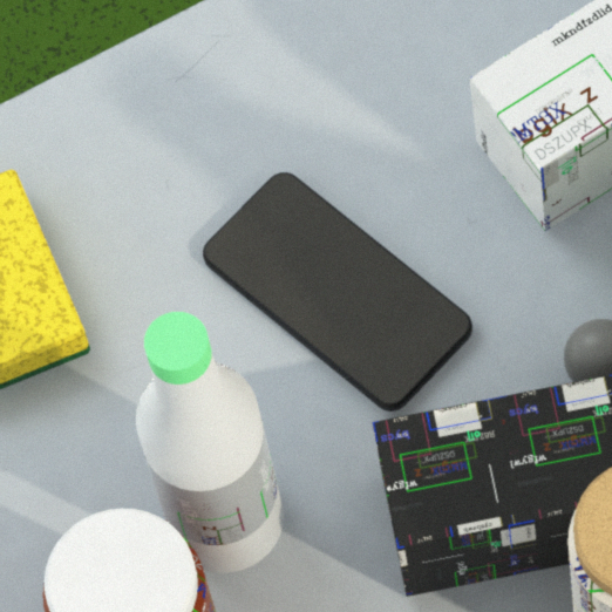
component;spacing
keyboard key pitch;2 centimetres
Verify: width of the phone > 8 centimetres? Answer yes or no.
No.
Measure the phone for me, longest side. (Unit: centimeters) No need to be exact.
14 centimetres.
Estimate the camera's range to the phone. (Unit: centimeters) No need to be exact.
228 centimetres.
